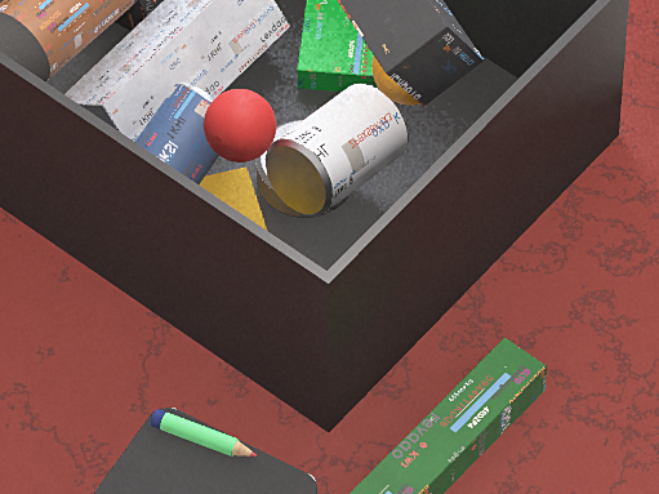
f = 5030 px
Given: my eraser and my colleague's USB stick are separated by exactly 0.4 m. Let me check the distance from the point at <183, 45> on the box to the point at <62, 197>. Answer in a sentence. Taking depth into account, the point at <183, 45> on the box and the point at <62, 197> are 0.18 m apart.
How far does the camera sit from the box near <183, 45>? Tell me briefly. The box near <183, 45> sits 4.34 m from the camera.
